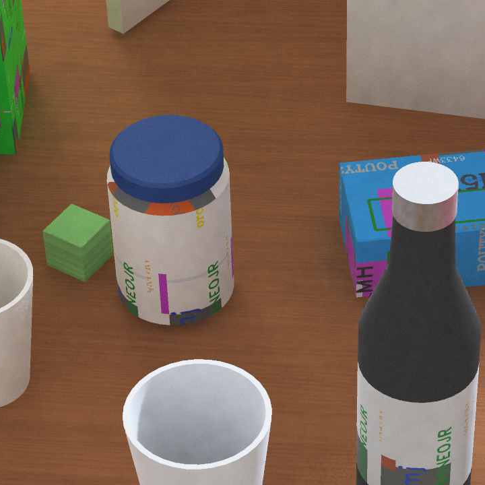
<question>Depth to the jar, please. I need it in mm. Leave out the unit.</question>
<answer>1124</answer>
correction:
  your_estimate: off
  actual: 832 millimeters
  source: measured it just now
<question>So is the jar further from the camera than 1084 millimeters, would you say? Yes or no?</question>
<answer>No.</answer>
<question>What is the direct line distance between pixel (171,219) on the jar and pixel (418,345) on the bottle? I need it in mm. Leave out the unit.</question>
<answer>159</answer>
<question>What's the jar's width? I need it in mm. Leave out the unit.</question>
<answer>51</answer>
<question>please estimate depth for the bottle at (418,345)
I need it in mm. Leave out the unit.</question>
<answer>705</answer>
